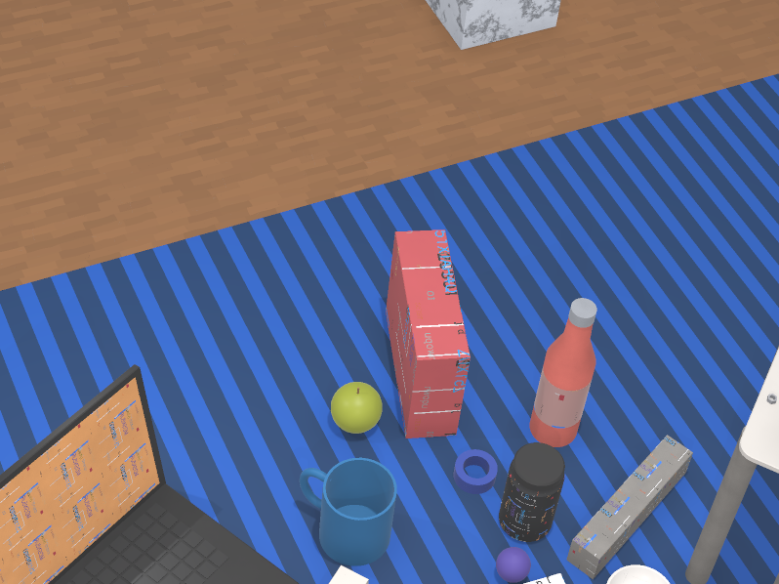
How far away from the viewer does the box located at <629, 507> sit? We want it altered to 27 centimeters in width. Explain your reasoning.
Actual span ~ 4.5 cm
Edges: (615, 493), (644, 519)
Span in the image = sqrt((644 - 615)**2 + (519 - 493)**2) = 39 px
Focal length ~ 1590 px
Distance from the camera = focal length * actual span / span in the image = 1590 * 4.5 / 39 = 183.5 cm
